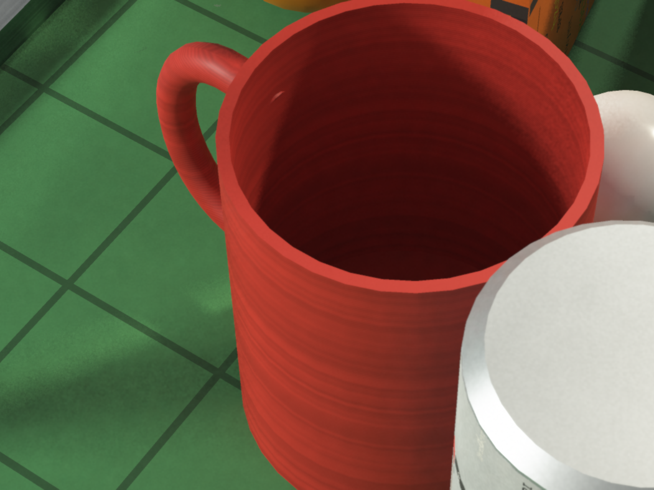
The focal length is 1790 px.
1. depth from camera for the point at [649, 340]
332 millimetres.
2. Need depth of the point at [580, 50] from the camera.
539 millimetres.
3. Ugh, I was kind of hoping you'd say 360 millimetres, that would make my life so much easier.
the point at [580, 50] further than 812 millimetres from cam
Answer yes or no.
No.
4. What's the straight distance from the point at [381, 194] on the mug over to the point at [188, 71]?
70 millimetres.
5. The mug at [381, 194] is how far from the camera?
470 millimetres.
